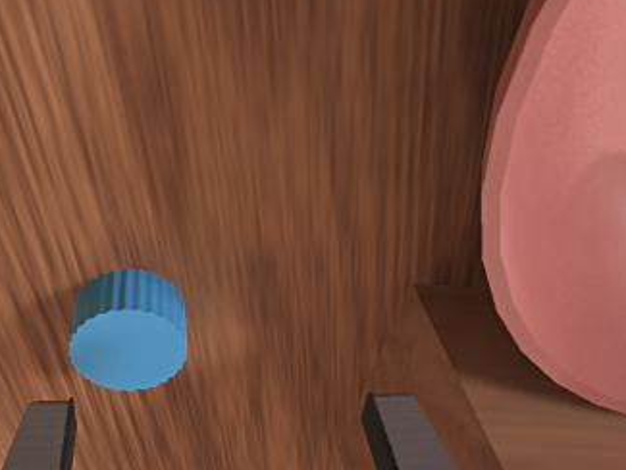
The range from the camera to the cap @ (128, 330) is 6 inches.
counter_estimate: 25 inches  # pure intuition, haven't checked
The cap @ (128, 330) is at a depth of 6 inches.
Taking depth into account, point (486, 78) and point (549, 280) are 2 inches apart.
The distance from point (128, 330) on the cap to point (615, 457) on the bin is 4 inches.
